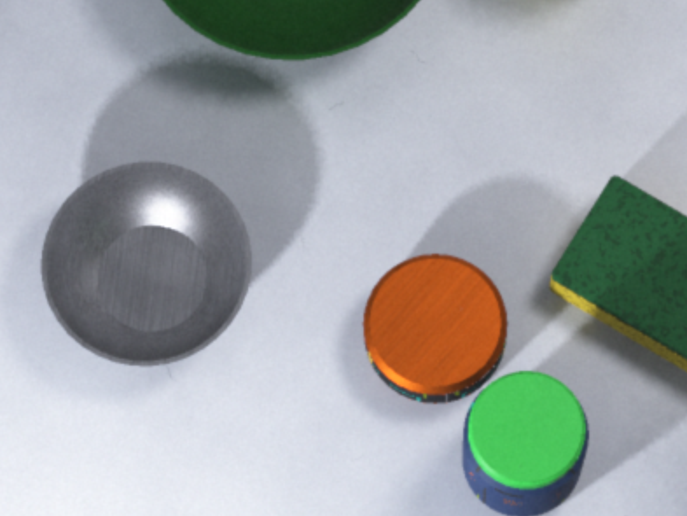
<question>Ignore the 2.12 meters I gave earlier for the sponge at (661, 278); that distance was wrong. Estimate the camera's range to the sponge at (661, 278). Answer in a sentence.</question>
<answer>Along the camera's viewing axis, the sponge at (661, 278) is 1.7 meters out.</answer>
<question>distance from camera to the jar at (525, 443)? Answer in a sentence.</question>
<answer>The distance between the lens and the jar at (525, 443) is 1.61 meters.</answer>
